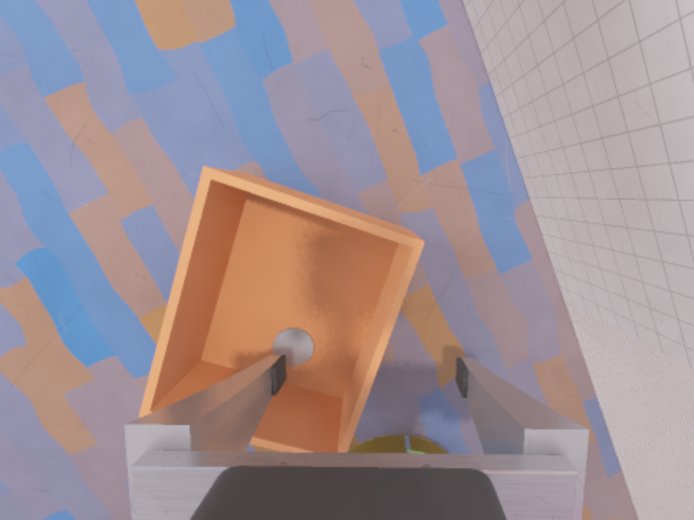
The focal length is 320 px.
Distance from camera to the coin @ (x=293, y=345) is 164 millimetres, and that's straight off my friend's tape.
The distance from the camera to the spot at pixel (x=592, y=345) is 1054 millimetres.
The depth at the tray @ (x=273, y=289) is 161 millimetres.
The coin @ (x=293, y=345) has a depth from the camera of 164 millimetres.
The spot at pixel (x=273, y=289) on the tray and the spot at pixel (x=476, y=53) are 143 millimetres apart.
